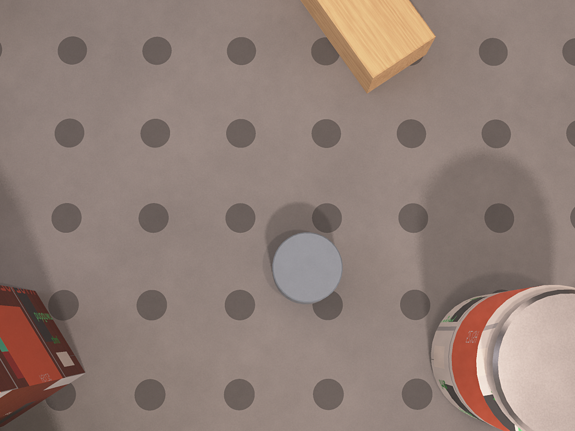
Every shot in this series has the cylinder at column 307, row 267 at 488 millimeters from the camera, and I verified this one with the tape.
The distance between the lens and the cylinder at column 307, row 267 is 488 millimeters.
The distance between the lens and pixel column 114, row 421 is 510 millimeters.
